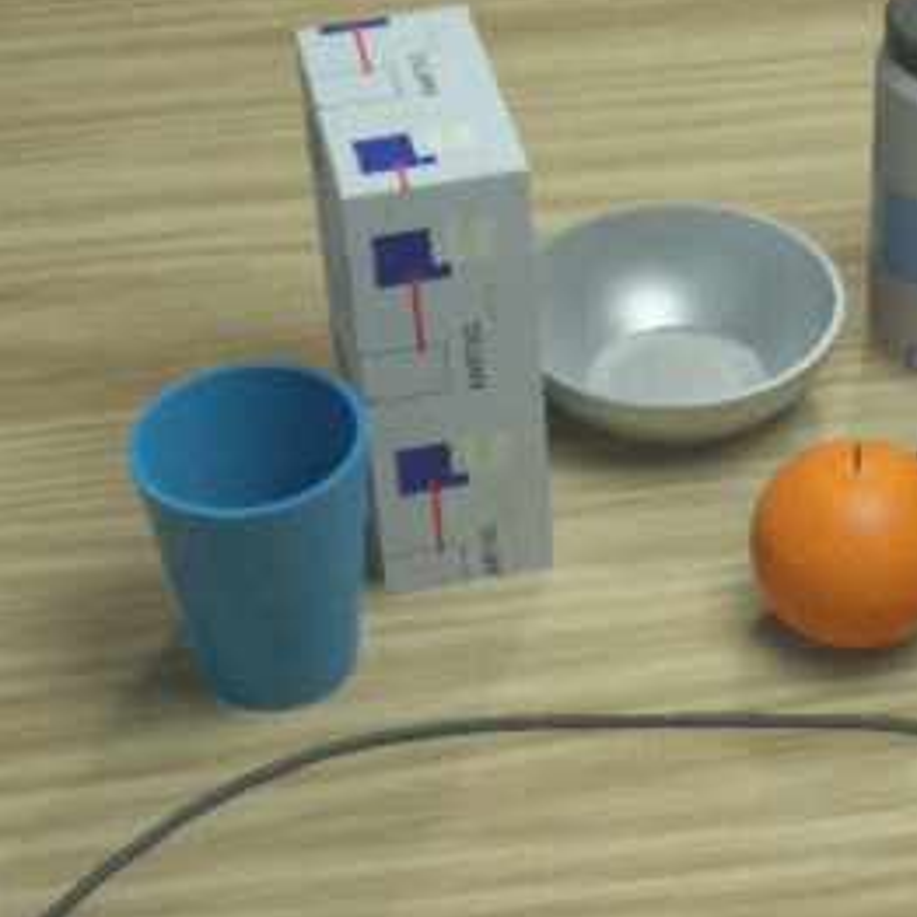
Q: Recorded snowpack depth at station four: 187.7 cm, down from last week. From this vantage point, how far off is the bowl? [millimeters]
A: 972 millimetres
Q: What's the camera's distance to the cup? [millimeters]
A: 776 millimetres
